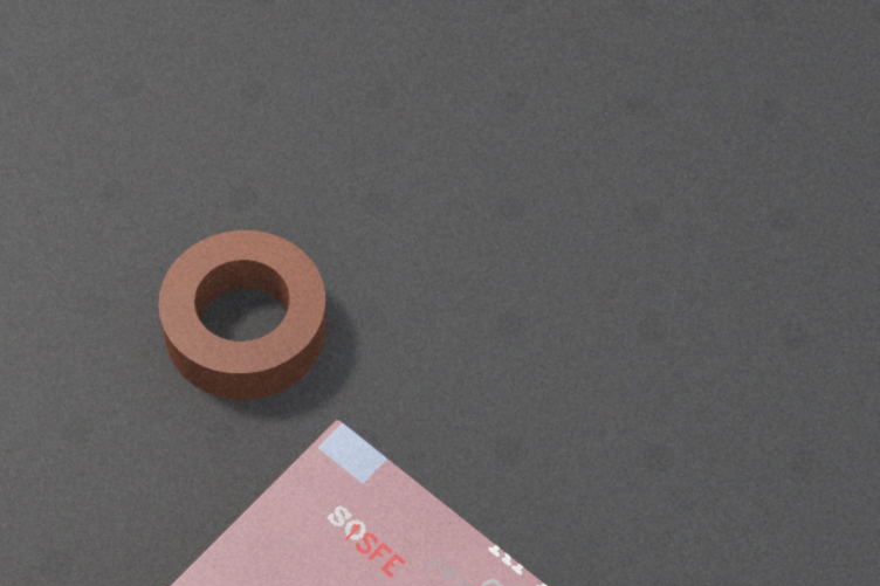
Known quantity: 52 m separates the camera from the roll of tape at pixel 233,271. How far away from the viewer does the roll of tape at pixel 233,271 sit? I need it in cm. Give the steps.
52 m can't be right, so I'll go by the picture.
Real span ~ 5.5 cm
Endpoints: (160, 315), (324, 315)
Apparent span = 324 - 160 = 164 px
Focal length ~ 1560 px
Depth = focal length * real span / apparent span = 1560 * 5.5 / 164 = 52.3 cm
